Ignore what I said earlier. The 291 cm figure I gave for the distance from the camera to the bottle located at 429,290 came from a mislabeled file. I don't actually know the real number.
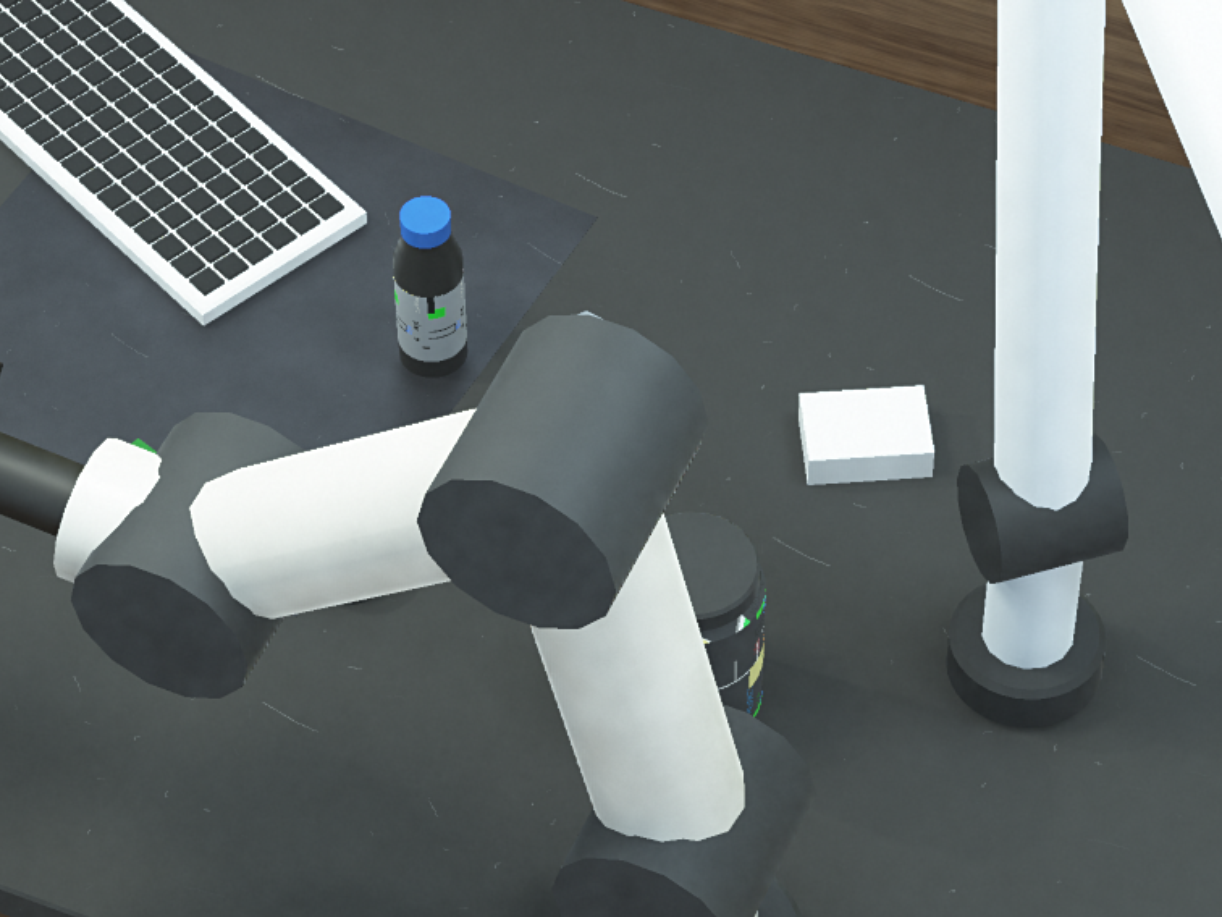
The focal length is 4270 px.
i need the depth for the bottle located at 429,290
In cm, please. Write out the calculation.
True span ≈ 4.1 cm
Opposite edges: (395, 289), (463, 285)
Span in pixels = sqrt((463 - 395)^2 + (289 - 285)^2) = 68 px
Depth = focal length * true span / span in pixels = 4270 * 4.1 / 68 = 257.5 cm
